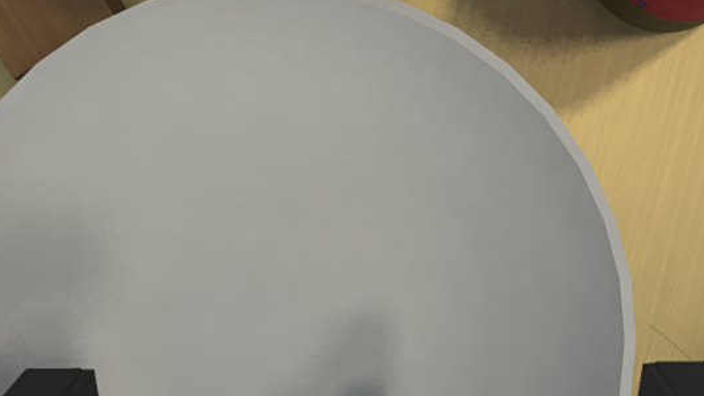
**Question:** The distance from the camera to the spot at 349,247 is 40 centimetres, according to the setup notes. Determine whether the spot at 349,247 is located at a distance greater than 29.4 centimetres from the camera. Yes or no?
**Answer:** Yes

